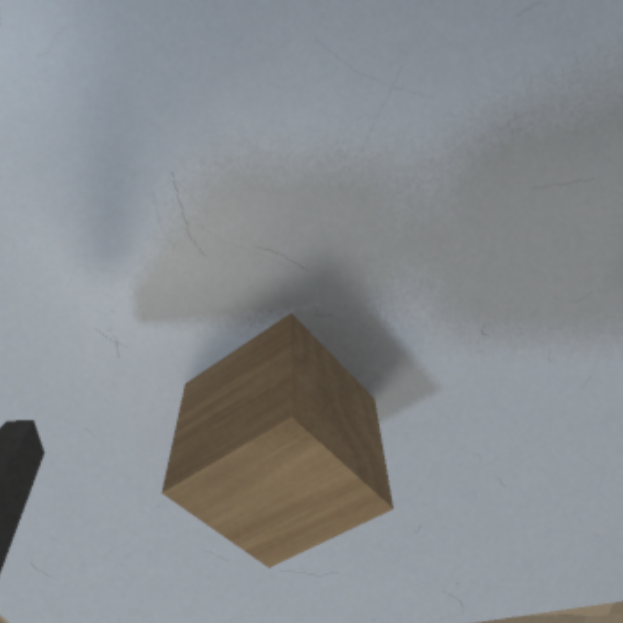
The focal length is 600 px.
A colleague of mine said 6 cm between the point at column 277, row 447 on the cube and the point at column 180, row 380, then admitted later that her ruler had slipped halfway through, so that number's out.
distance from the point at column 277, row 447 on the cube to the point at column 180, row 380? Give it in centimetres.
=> 4
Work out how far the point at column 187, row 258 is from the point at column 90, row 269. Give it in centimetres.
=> 2
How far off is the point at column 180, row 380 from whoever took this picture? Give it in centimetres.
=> 15
